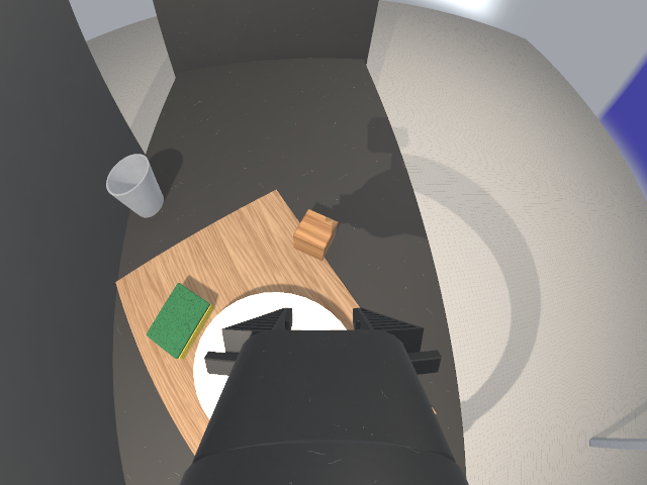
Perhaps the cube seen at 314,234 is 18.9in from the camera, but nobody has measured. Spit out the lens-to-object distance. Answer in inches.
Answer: Approximately 14.9in.
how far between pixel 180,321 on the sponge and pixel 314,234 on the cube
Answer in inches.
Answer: Approximately 8.5in.
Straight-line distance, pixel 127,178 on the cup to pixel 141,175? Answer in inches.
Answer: Approximately 1in.
